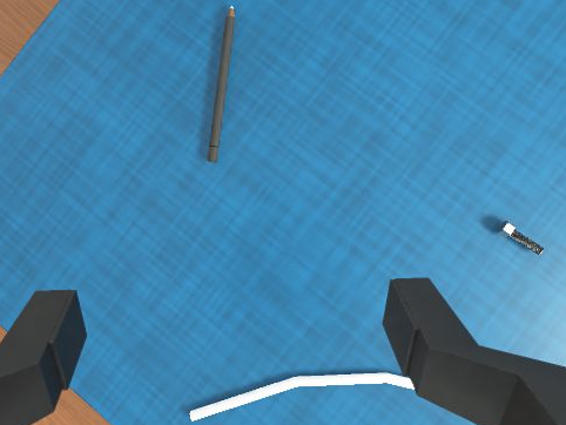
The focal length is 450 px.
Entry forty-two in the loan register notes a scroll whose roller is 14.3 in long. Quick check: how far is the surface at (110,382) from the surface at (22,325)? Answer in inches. 9.7
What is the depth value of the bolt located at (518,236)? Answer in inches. 12.2
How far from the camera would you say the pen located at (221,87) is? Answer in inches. 12.4
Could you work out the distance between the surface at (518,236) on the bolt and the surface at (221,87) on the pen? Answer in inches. 8.8
